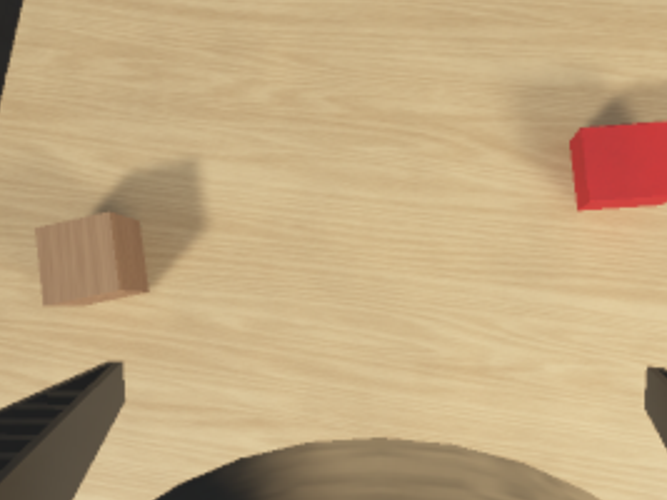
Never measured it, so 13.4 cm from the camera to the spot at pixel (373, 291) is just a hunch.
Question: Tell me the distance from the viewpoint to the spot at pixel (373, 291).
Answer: 39.2 cm

